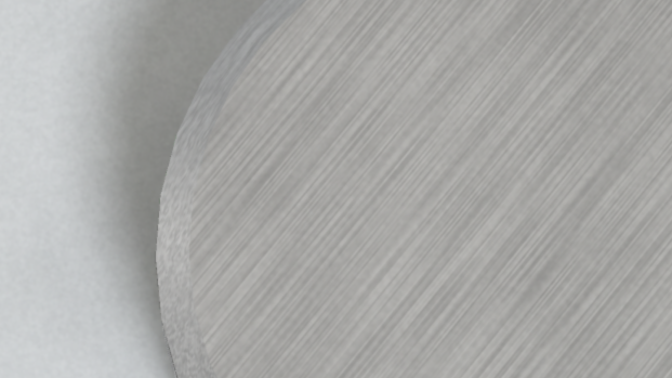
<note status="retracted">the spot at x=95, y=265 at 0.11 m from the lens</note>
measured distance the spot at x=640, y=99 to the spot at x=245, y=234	0.05 m.
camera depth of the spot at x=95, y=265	0.46 m.
